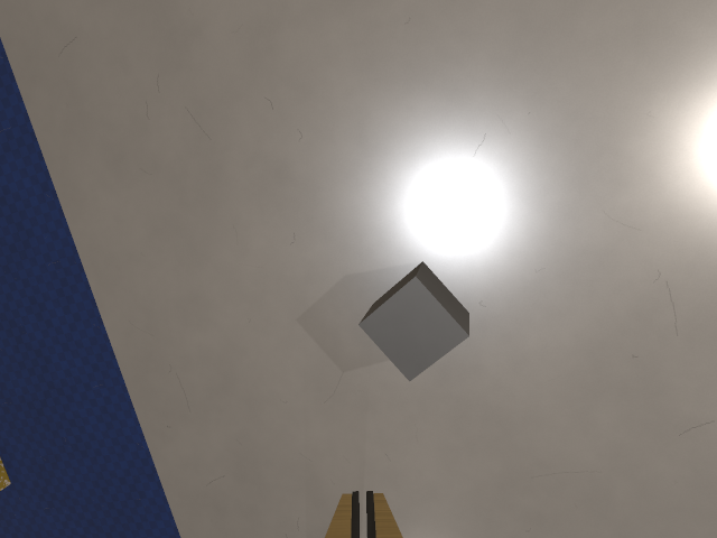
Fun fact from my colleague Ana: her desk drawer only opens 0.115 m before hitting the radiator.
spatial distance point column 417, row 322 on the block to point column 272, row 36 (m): 0.204
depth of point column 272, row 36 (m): 0.298
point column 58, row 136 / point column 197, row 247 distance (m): 0.137
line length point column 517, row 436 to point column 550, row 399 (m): 0.035
